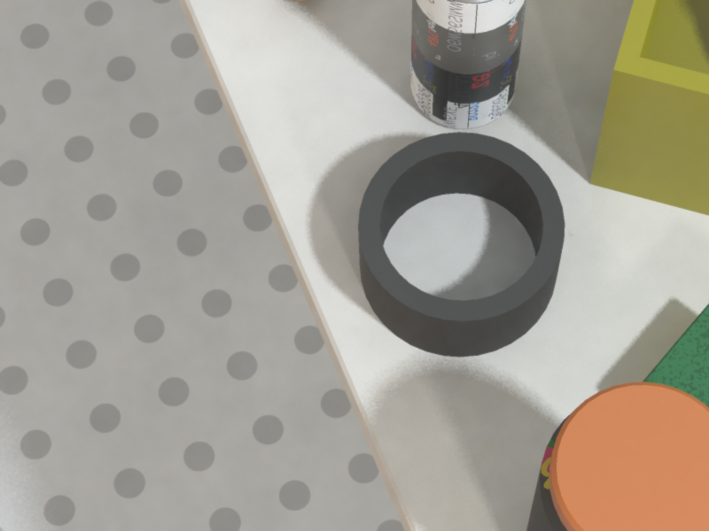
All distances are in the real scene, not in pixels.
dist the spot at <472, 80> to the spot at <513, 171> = 0.05 m
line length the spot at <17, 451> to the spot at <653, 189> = 0.78 m
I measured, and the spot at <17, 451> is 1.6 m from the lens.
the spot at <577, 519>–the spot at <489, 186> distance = 0.24 m
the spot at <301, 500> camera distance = 1.58 m
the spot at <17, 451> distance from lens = 1.6 m
